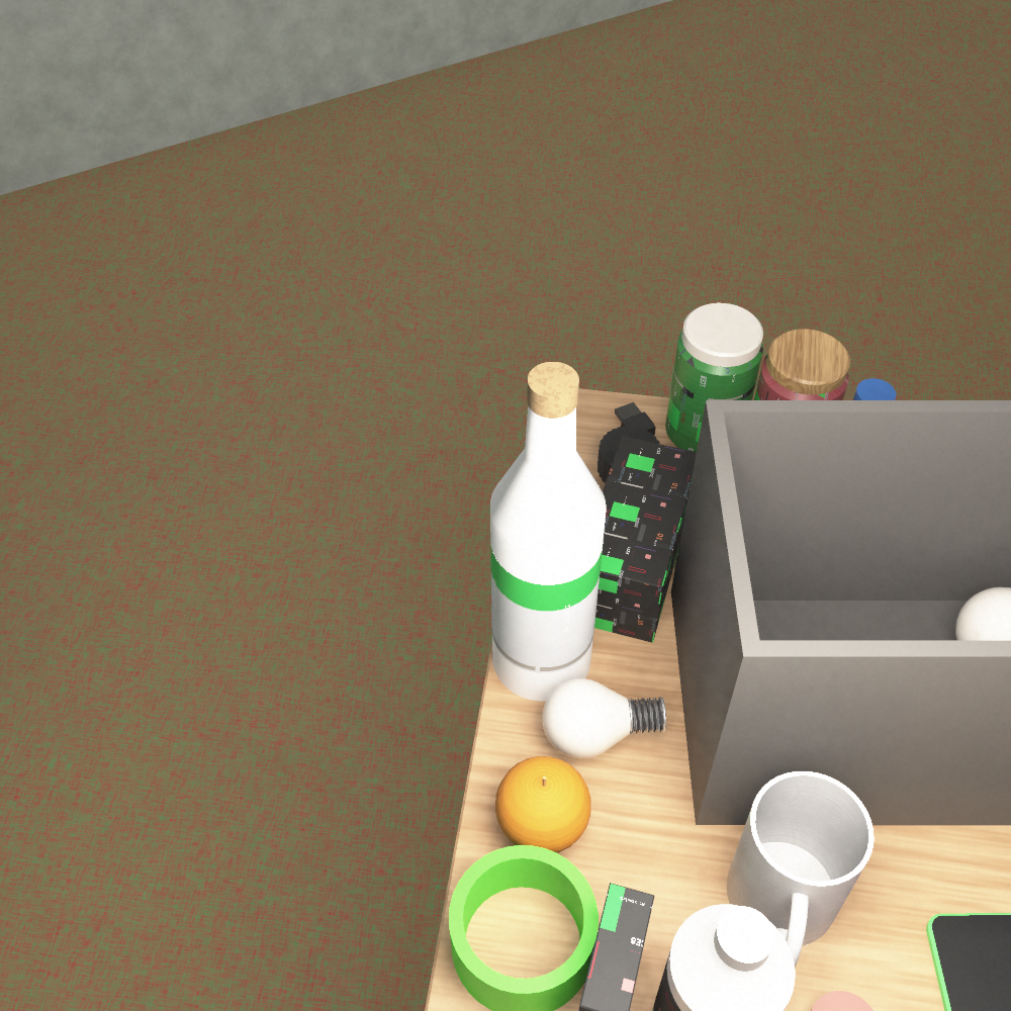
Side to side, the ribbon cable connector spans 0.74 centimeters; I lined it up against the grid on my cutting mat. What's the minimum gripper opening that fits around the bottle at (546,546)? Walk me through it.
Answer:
Distance ≈ 77.5 cm
Endpoints: (490, 531), (603, 531)
Span in pixels = 603 − 490 = 113 px
Focal length ≈ 1200 px
Actual span = distance × span in pixels ÷ focal length = 77.5 × 113 ÷ 1200 = 7.3 cm
